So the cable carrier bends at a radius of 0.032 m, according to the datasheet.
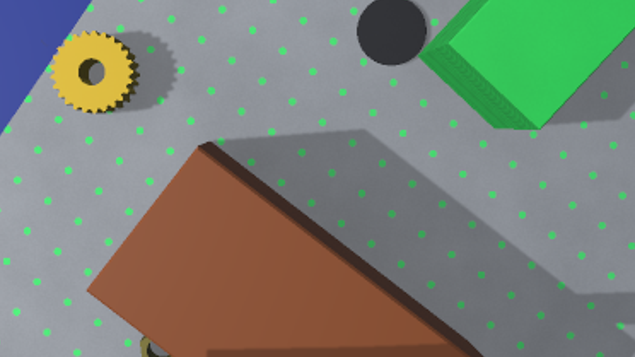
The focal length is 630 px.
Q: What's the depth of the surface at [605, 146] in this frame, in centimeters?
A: 23.2 centimeters
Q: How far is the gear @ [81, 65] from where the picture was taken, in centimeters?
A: 20 centimeters
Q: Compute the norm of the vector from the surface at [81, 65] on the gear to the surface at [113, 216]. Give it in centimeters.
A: 5.3 centimeters
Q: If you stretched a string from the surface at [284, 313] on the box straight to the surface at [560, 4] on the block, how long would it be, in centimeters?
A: 12 centimeters
